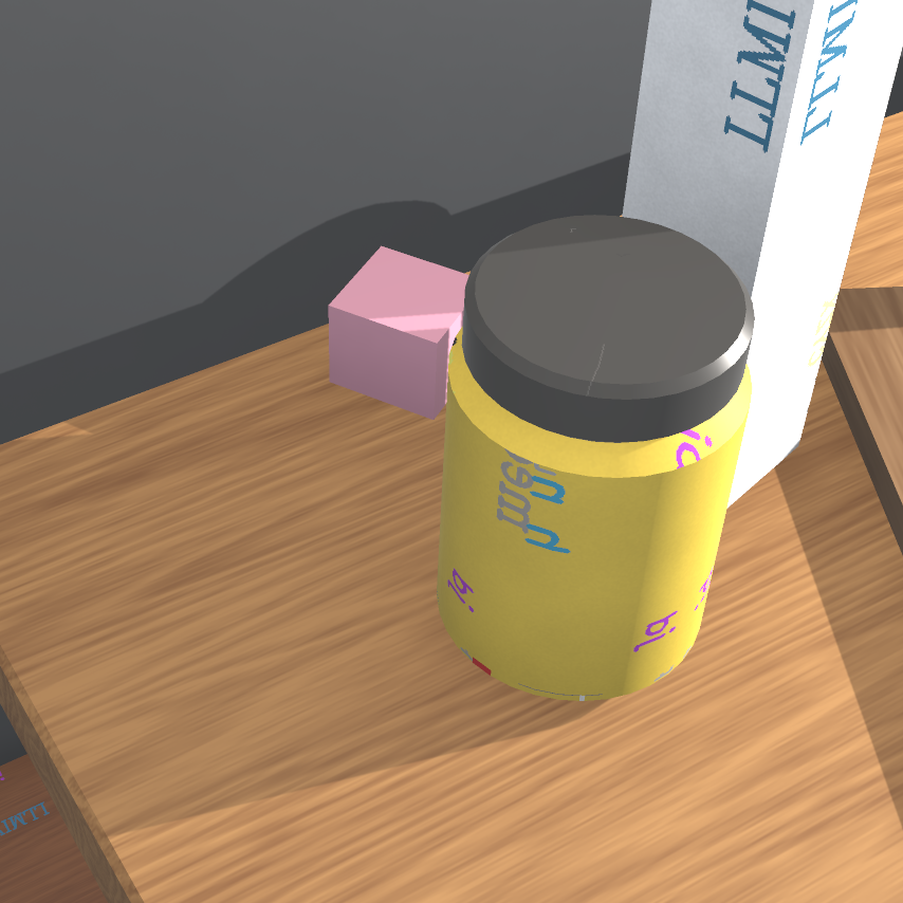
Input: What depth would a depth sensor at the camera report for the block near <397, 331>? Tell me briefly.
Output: The scene depth at the block near <397, 331> is 42.2 cm.
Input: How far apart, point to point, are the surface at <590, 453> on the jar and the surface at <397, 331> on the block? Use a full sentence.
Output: The vector from the surface at <590, 453> on the jar to the surface at <397, 331> on the block has a length of 11.8 cm.
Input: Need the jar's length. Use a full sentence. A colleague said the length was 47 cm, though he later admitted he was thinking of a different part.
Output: The span of the jar along its longest direction is 10.6 cm.
